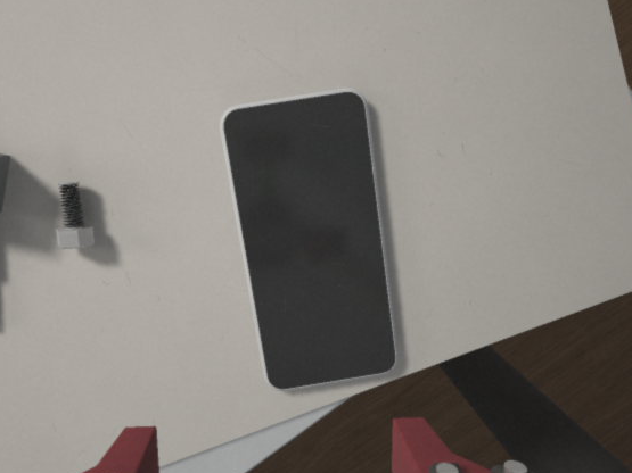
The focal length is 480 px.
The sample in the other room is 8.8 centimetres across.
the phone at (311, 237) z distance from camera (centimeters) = 24.3
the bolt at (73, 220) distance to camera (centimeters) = 22.5
